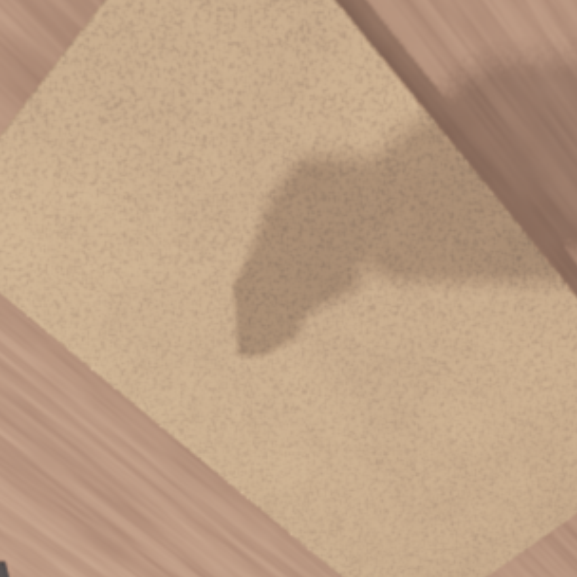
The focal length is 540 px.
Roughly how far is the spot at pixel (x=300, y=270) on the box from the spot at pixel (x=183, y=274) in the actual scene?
1.5 in.
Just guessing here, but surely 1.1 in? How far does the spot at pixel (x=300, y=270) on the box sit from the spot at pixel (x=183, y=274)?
1.5 in.
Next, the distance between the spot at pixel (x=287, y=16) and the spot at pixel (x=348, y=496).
6.4 in.
